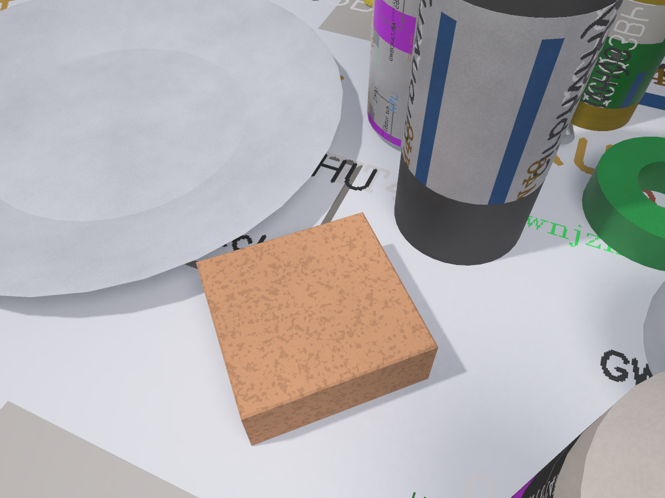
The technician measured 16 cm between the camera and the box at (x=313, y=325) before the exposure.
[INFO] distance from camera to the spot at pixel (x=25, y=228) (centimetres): 20.7
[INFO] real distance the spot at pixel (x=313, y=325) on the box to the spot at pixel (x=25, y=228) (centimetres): 12.6
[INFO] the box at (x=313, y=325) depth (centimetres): 16
